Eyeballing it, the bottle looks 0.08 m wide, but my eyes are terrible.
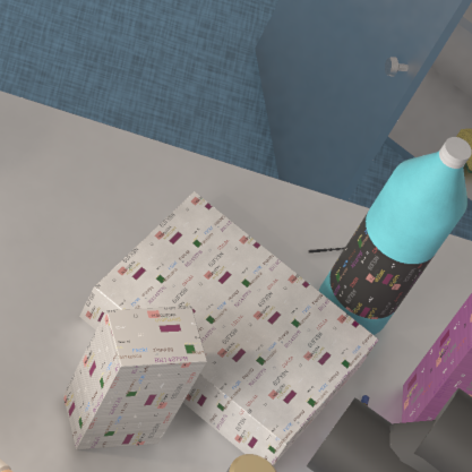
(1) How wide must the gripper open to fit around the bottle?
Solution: 0.09 m
